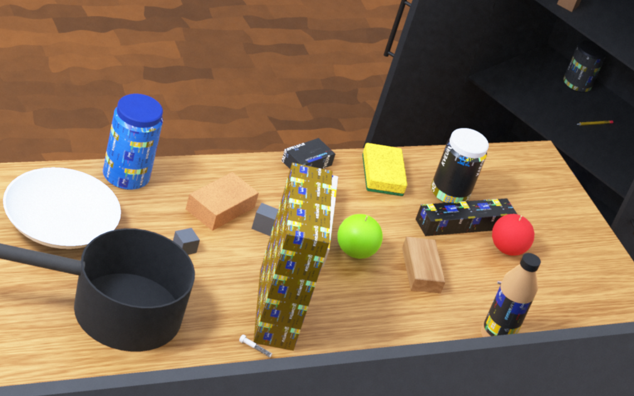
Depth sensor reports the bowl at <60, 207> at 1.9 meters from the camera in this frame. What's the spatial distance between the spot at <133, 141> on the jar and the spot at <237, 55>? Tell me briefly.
1.25 meters
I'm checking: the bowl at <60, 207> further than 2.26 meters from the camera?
nope
